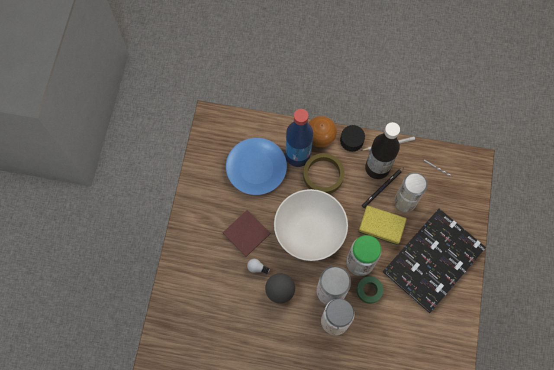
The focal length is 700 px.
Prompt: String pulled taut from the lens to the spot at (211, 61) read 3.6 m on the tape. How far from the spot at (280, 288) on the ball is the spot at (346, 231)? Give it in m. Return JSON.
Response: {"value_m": 0.26}

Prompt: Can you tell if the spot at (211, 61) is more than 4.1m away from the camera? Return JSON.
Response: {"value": false}

